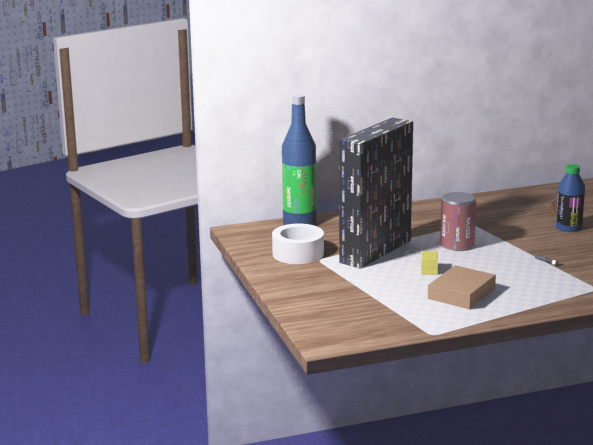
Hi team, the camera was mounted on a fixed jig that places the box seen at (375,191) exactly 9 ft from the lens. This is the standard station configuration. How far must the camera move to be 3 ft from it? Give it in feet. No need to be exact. 6 ft
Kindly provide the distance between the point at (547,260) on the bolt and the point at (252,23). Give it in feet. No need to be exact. Roughly 3 ft
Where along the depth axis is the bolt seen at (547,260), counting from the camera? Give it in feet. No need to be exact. Roughly 9 ft
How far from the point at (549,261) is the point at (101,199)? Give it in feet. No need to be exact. Roughly 5 ft
